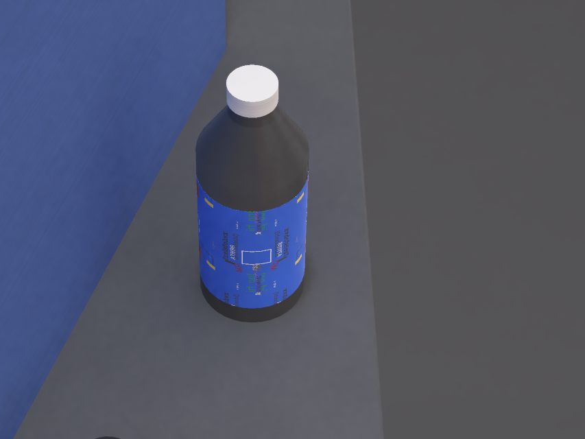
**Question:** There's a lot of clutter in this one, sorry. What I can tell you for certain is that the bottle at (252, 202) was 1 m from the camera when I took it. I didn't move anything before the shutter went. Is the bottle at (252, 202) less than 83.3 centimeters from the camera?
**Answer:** No.

